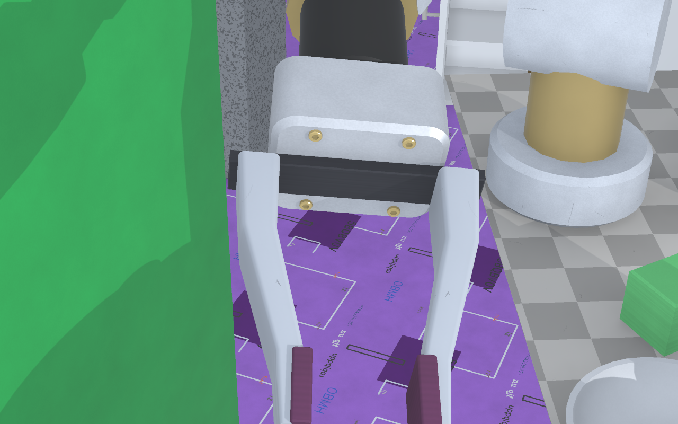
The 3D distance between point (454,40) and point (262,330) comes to 225.4 cm.
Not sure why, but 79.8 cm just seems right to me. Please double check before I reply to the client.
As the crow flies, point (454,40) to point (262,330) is 225.4 cm.
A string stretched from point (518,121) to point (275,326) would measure 36.9 cm.
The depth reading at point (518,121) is 67.4 cm.
